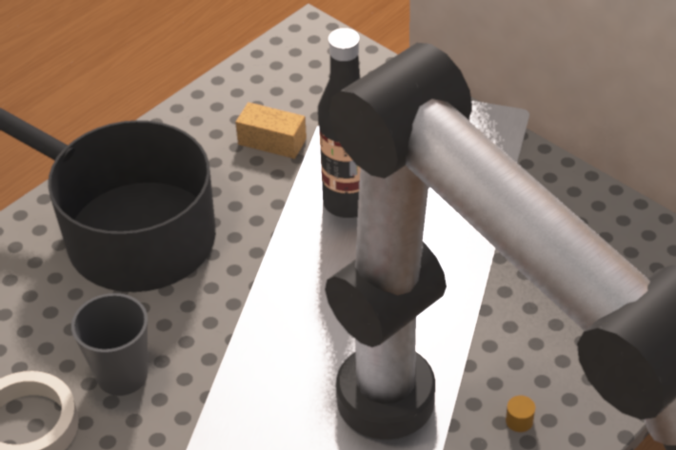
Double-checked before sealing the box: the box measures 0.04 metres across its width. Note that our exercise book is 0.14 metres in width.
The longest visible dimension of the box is 0.07 metres.
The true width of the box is 0.04 metres.
